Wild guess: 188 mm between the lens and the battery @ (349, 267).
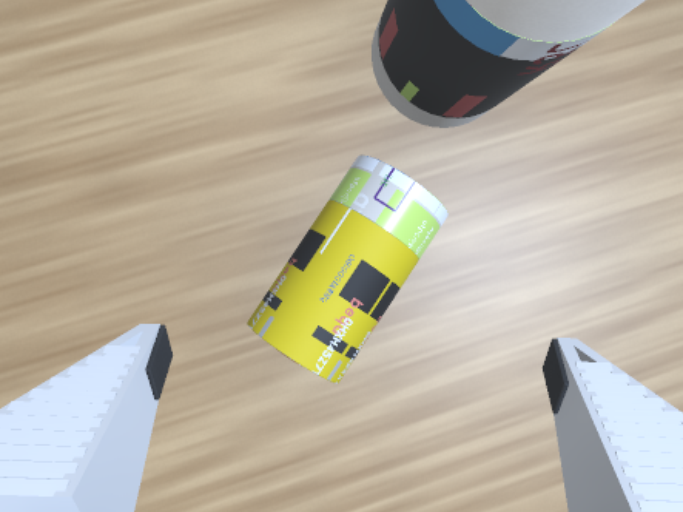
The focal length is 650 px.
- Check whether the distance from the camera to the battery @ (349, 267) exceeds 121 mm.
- yes
